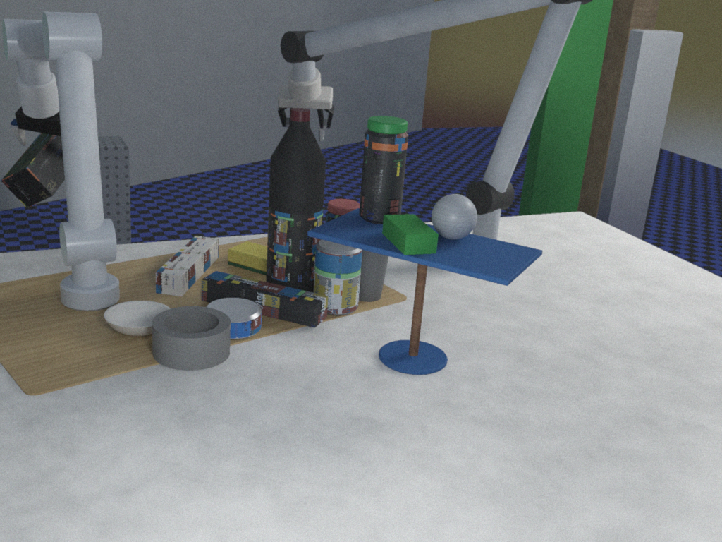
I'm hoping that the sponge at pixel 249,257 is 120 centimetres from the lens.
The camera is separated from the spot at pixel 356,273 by 134 centimetres.
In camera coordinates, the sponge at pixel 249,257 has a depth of 149.9 centimetres.
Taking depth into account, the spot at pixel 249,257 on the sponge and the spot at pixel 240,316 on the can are 27.5 centimetres apart.
